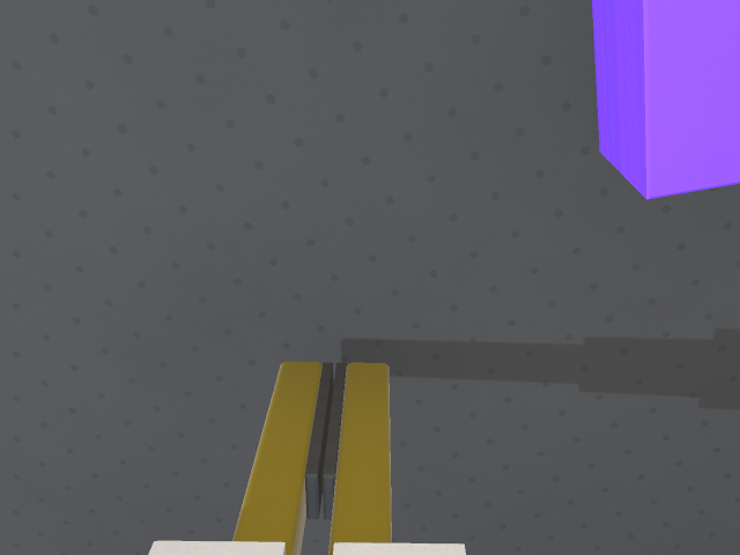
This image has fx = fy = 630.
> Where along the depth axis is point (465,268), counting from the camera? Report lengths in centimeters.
14.7
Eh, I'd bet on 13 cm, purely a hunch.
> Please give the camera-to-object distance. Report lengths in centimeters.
14.7
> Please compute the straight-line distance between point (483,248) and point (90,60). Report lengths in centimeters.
9.2
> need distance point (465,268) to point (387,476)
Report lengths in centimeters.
5.4
